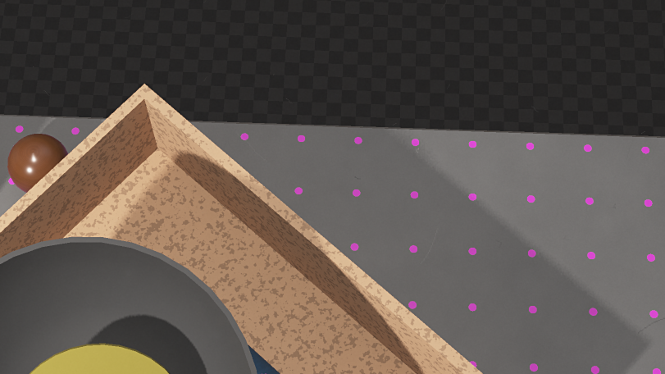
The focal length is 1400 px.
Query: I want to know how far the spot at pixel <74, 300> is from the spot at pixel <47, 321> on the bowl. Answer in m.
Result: 0.02
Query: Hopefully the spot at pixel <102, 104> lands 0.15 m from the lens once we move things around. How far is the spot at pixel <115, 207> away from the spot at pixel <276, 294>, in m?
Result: 0.121
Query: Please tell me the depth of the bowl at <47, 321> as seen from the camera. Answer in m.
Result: 0.797
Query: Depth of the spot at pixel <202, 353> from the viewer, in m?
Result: 0.787
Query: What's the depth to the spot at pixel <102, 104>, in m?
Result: 1.842
